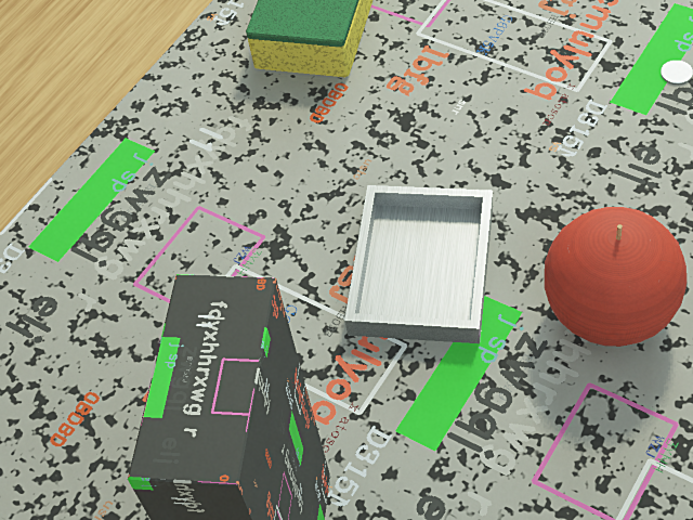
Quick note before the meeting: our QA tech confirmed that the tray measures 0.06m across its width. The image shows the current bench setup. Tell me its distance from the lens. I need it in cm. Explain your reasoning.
Actual size = 6.0 cm (from the question)
Edge pixels: (355, 256), (486, 269)
Size in the image = √((486 - 355)² + (269 - 256)²) = 132 px
Focal length ≈ 1260 px
Distance from the camera = focal length · actual size / size in the image = 1260 · 6.0 / 132 = 57.3 cm
